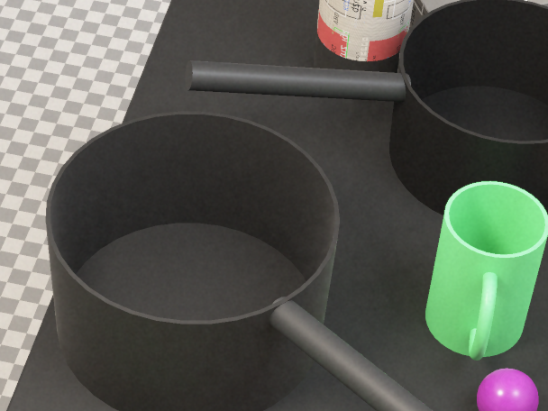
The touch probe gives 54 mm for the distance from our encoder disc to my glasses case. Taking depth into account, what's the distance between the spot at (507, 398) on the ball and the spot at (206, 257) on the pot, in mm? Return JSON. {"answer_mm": 260}
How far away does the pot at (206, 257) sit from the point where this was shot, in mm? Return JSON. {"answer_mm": 1255}
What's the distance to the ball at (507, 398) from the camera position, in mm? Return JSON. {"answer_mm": 1134}
